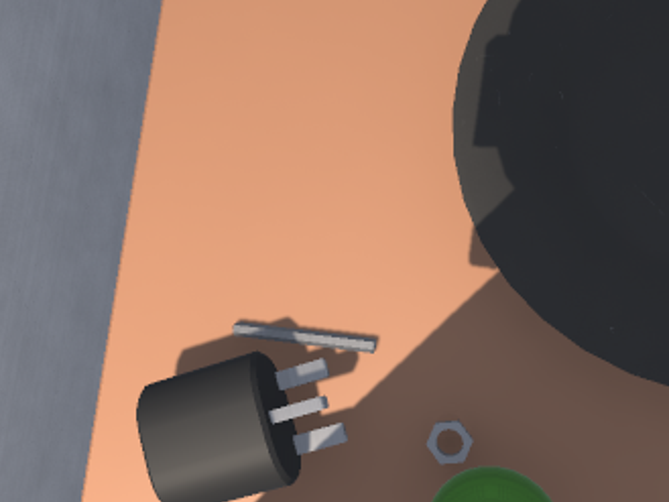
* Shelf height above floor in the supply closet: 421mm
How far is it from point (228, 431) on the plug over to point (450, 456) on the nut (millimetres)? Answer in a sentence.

I'd say 71 mm.

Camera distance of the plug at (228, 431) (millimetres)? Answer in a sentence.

It's about 214 mm away.

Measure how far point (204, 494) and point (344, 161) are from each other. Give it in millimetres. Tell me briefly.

Estimated: 122 mm.

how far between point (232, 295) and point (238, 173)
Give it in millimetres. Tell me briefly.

Roughly 45 mm in a straight line.

